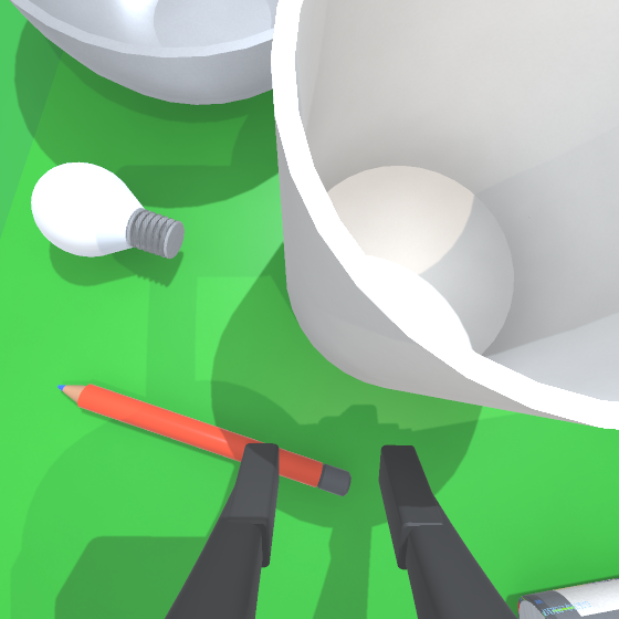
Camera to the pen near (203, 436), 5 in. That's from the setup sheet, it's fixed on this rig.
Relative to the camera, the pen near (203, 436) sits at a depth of 5 in.
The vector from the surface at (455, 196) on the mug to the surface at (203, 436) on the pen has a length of 5.1 in.
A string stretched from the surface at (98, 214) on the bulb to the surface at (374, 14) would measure 3.7 in.
